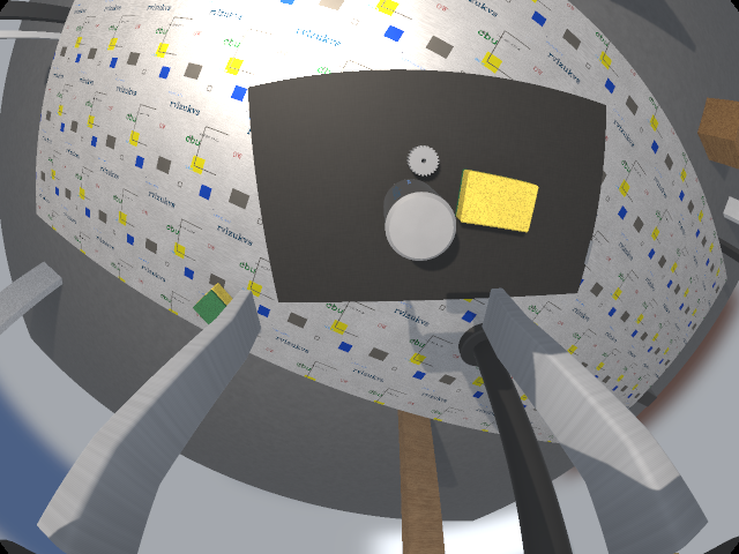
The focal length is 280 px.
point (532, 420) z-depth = 61 cm
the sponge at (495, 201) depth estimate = 34 cm
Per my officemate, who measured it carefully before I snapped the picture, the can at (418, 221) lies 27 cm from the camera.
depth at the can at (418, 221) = 27 cm
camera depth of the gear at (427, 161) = 32 cm
